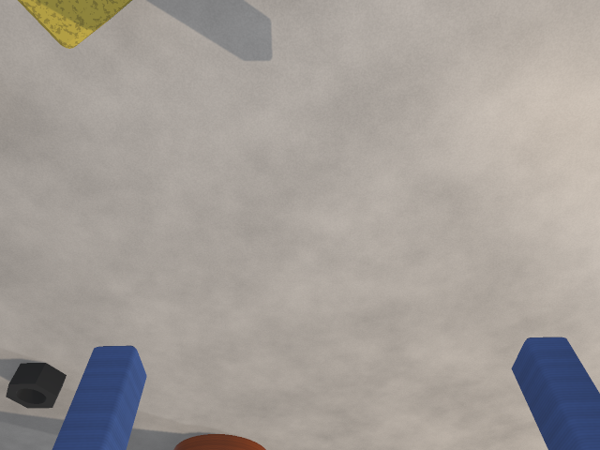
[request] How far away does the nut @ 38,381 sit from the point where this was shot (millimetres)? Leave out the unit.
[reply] 309
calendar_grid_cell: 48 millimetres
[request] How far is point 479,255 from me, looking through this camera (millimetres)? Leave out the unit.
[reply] 253
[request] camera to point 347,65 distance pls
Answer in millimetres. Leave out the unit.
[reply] 185
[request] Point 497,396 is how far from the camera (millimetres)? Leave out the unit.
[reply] 346
